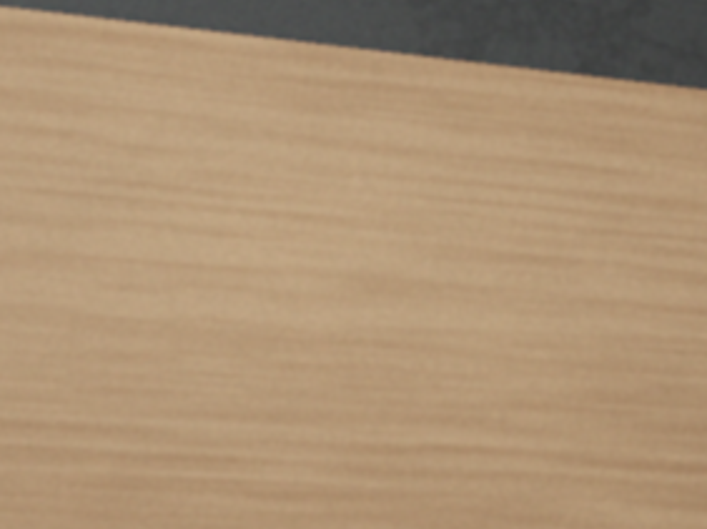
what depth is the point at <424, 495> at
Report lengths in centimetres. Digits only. 19.3
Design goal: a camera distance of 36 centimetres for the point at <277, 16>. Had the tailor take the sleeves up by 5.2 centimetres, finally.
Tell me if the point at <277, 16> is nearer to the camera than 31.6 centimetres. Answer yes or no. Yes
